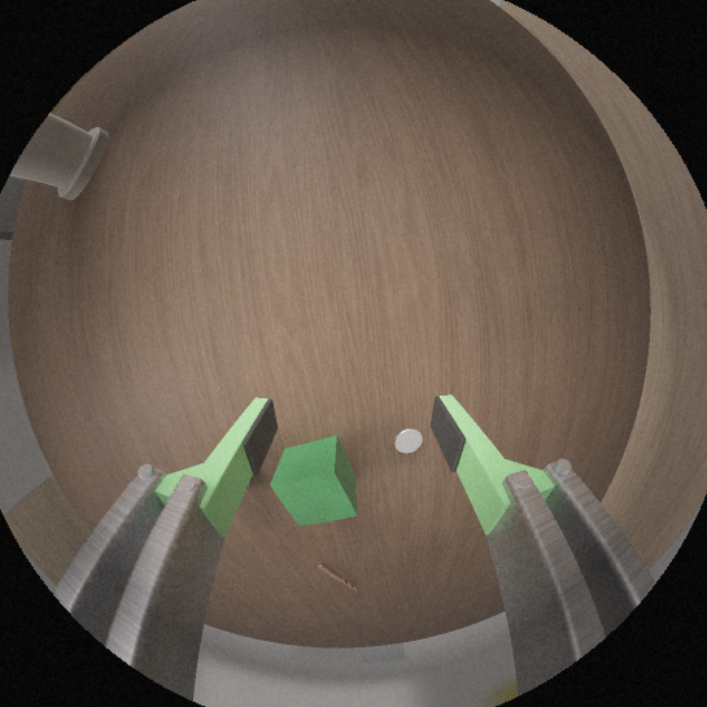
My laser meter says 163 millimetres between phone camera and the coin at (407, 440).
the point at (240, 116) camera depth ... 110 millimetres
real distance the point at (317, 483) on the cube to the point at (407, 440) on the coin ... 73 millimetres
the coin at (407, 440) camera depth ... 163 millimetres
